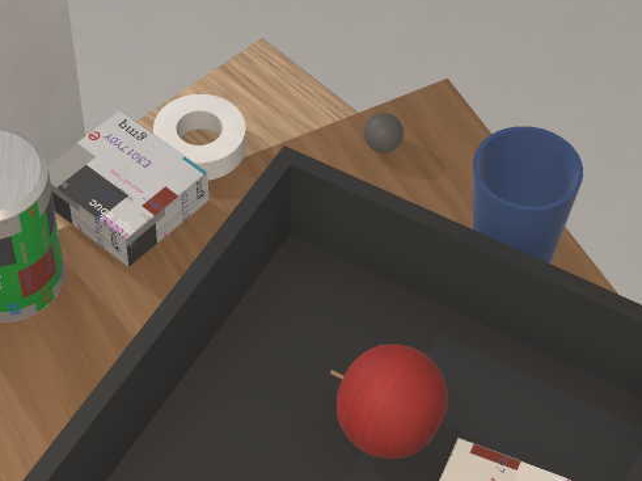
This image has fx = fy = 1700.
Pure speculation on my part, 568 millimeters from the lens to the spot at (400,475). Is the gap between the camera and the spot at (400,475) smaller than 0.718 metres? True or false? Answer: False
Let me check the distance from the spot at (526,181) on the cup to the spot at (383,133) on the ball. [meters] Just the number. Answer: 0.123
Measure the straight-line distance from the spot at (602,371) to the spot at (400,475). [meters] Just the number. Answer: 0.147
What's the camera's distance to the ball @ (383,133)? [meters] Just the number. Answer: 1.169
